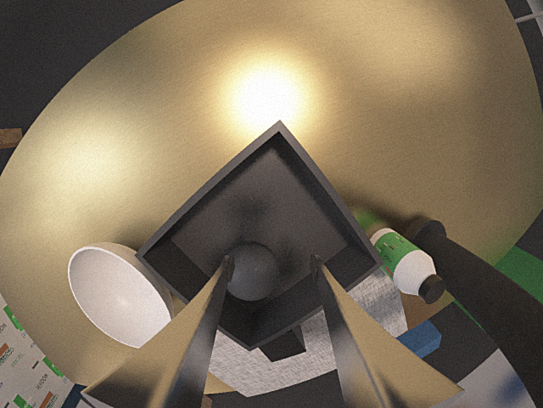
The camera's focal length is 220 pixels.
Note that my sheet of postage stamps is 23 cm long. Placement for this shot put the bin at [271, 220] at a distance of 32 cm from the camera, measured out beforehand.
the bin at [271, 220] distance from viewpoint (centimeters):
32
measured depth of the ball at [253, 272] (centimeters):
26
